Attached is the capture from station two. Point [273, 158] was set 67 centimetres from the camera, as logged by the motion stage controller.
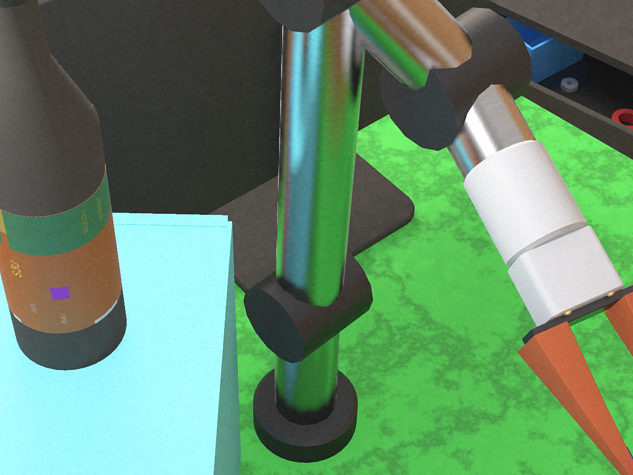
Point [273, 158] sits 67 centimetres from the camera.
